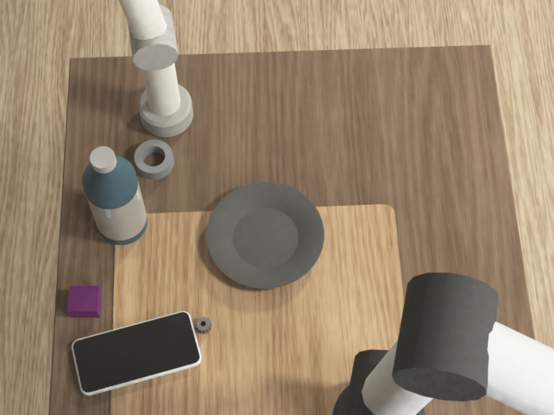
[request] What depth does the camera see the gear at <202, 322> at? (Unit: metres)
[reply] 1.356
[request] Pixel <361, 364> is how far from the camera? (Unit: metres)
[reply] 1.196
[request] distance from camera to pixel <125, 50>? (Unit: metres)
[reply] 2.405
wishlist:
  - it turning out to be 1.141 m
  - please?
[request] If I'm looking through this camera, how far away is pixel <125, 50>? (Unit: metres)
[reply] 2.405
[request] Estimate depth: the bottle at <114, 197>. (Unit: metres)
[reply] 1.296
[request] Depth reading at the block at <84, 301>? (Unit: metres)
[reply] 1.353
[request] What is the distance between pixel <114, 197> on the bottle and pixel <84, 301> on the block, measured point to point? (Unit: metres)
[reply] 0.152
